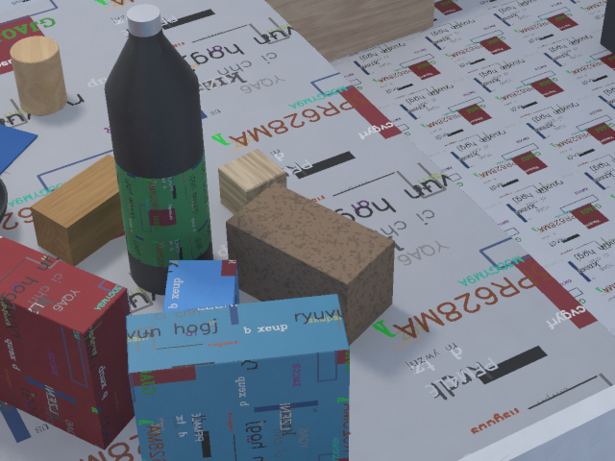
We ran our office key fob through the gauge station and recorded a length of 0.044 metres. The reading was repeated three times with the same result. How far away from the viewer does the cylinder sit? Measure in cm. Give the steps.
True size: about 9.4 cm
Edge pixels: (32, 37), (46, 114)
Apparent size = sqrt((46 - 32)^2 + (114 - 37)^2) = 78 px
Focal length: about 1310 px
Depth = focal length * true size / apparent size = 1310 * 9.4 / 78 = 157.9 cm
